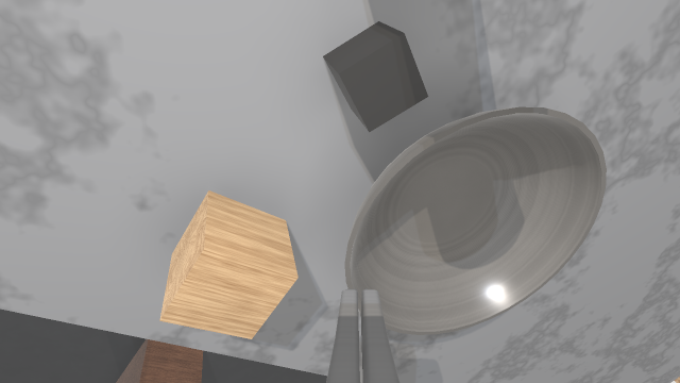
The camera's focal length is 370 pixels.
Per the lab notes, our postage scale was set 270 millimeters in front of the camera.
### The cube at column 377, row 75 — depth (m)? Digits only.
0.163

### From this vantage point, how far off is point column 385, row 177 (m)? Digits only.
0.178

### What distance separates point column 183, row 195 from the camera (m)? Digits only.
0.205

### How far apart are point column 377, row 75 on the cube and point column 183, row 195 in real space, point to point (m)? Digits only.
0.124

